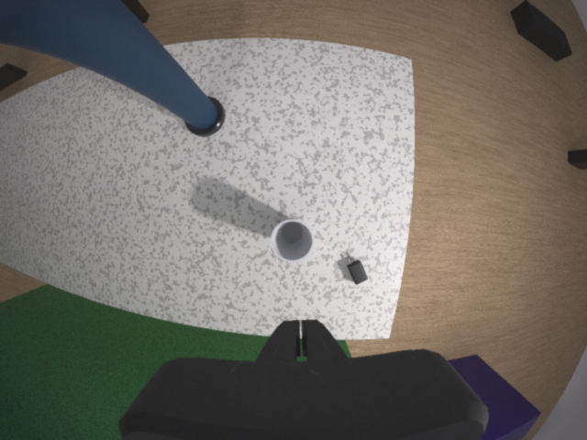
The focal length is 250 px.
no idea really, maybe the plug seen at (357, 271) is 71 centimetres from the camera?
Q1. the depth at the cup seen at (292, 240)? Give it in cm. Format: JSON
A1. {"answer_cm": 51.7}

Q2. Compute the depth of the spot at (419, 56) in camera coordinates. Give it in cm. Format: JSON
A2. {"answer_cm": 118.2}

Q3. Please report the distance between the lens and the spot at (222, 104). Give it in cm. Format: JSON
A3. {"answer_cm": 49.4}

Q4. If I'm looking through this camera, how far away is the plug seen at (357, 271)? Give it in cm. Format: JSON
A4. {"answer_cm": 50.7}

